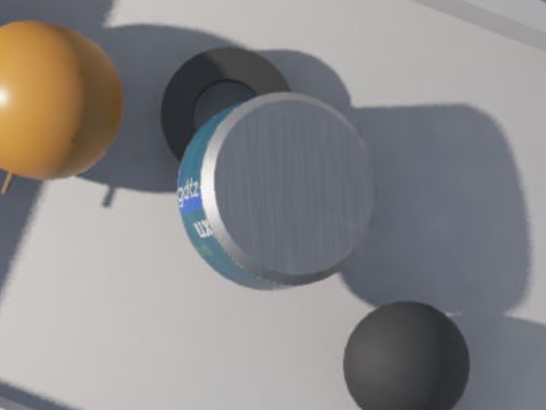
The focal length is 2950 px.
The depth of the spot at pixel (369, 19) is 1.3 m.
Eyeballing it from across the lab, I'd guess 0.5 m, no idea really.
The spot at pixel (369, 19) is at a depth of 1.3 m.
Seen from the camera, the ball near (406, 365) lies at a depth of 1.3 m.
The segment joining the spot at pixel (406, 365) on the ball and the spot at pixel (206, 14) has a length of 0.2 m.
